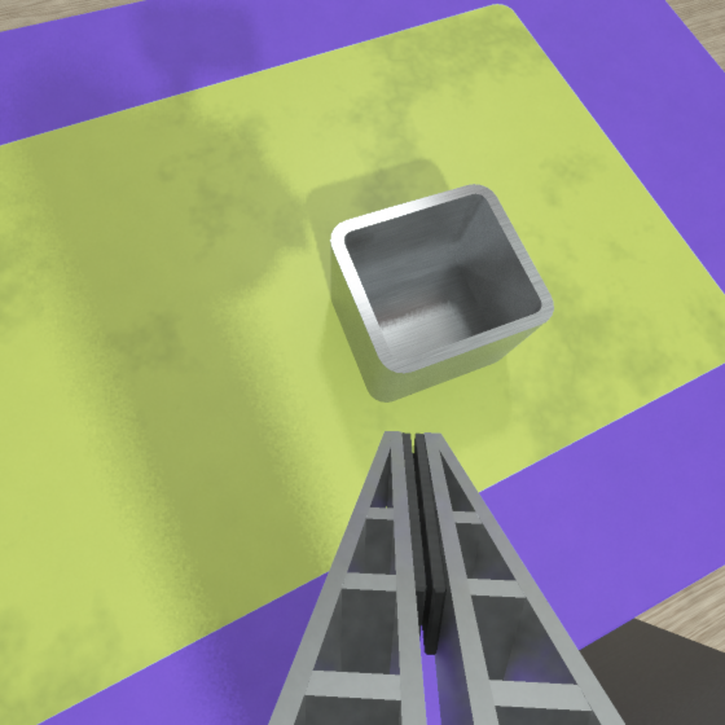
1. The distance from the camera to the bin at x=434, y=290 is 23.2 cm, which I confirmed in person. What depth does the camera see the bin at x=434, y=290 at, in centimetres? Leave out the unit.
23.2
